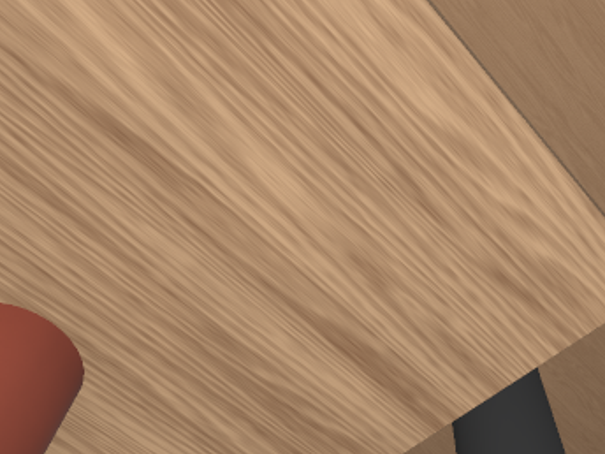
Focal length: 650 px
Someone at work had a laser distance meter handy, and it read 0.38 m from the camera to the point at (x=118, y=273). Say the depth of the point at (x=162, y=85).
0.325 m

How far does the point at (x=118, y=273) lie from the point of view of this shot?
0.38 m

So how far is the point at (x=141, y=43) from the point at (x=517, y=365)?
0.275 m

